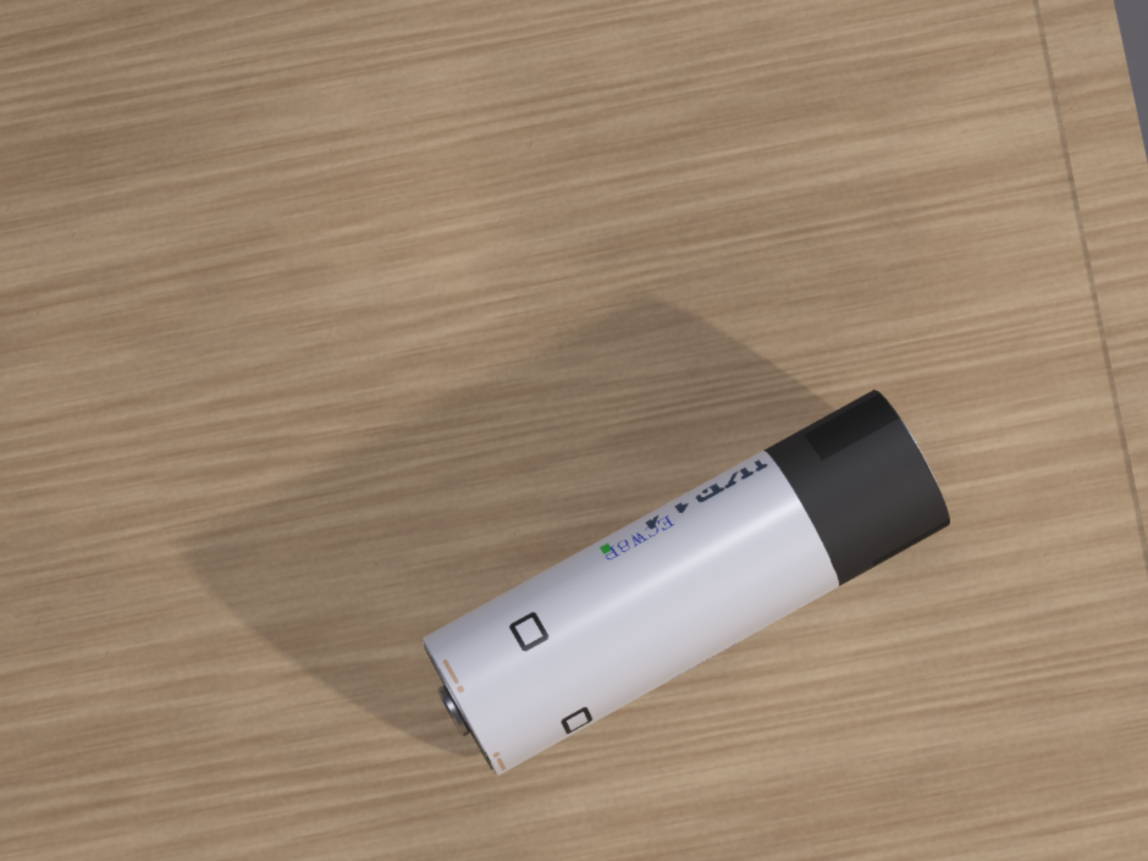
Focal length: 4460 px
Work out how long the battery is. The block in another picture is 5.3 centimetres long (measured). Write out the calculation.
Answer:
Distance ~ 59.2 cm
Endpoints: (448, 713), (921, 452)
Apparent size = sqrt((921 - 448)**2 + (713 - 452)**2) = 540 px
Physical size = distance * apparent size / focal length = 59.2 * 540 / 4460 = 7.2 cm
